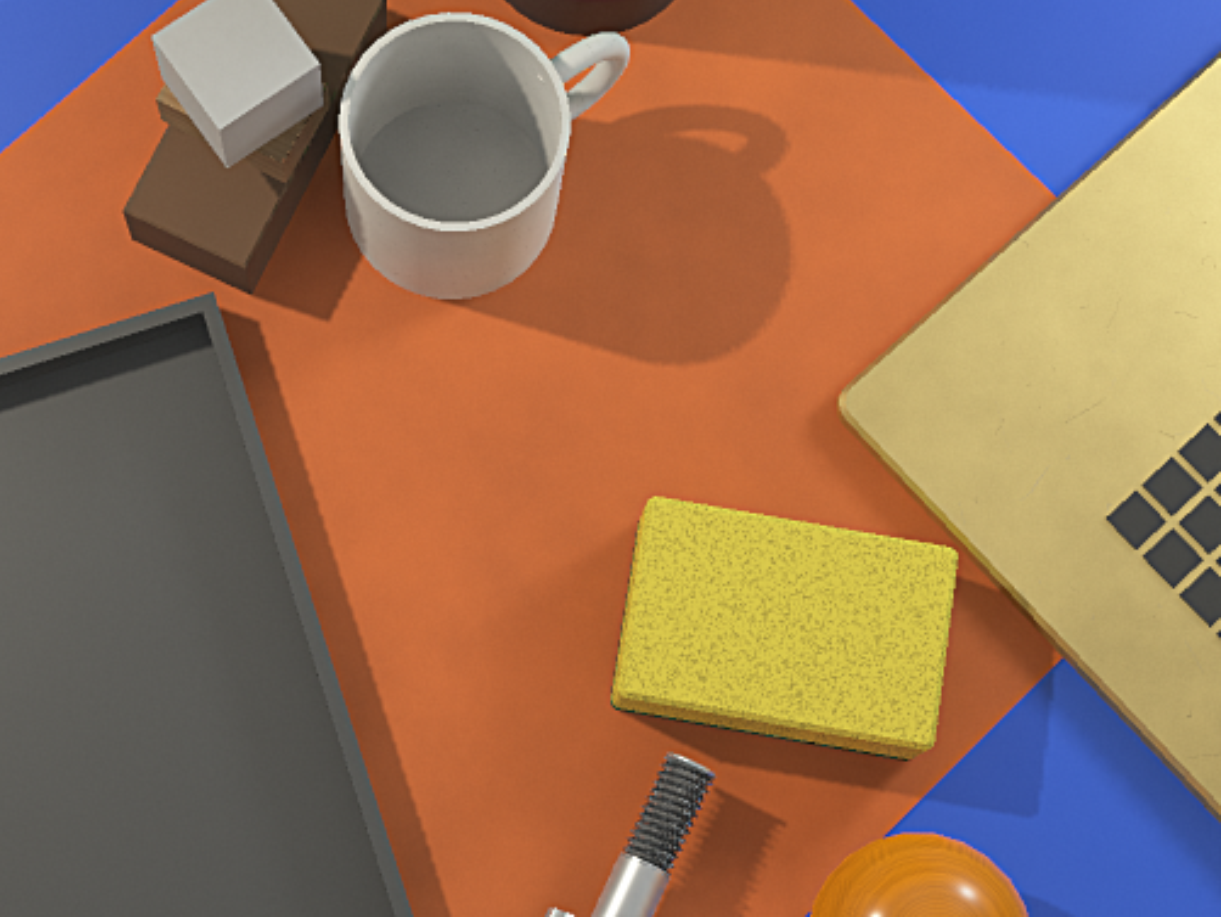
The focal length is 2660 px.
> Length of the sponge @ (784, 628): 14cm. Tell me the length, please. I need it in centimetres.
14cm end to end.
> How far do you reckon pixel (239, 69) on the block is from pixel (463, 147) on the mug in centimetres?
It comes to 16cm.
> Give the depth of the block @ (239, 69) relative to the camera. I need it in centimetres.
113cm.
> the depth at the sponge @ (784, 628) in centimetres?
115cm from the camera.
